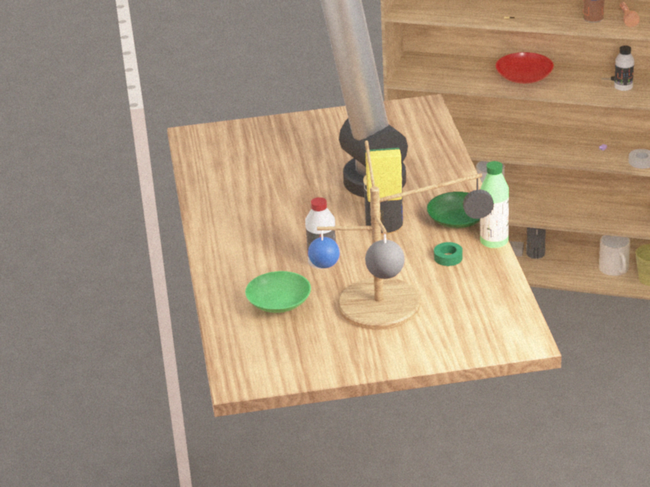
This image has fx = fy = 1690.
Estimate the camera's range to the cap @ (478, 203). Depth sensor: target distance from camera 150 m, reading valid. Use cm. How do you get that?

150 m can't be right, so I'll go by the picture.
True span ≈ 5.4 cm
Edge pixels: (463, 208), (492, 199)
Span in pixels = √((492 - 463)² + (208 - 199)²) = 30 px
Depth = focal length · true span / span in pixels = 1690 · 5.4 / 30 = 304.2 cm
